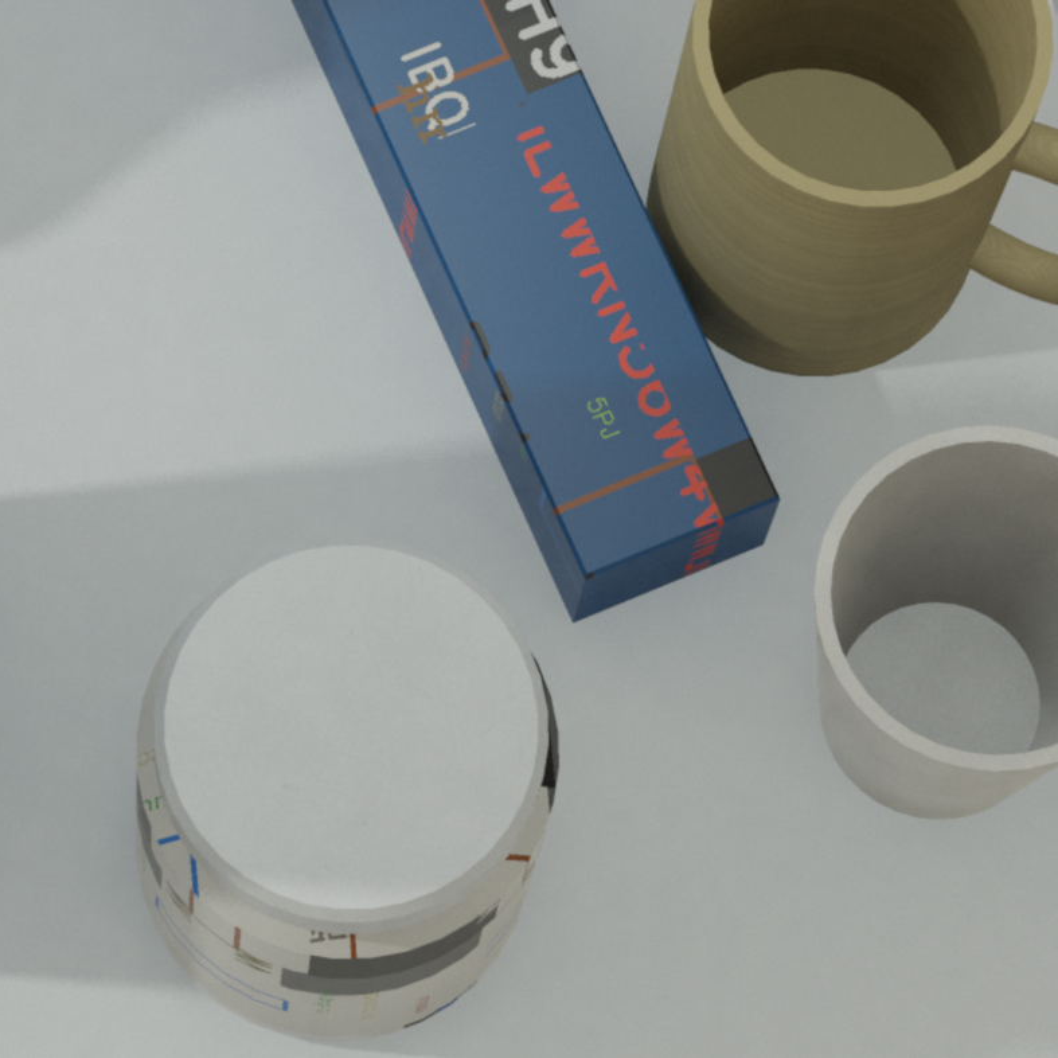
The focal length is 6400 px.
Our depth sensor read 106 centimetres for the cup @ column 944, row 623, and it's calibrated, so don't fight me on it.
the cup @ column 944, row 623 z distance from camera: 106 centimetres.
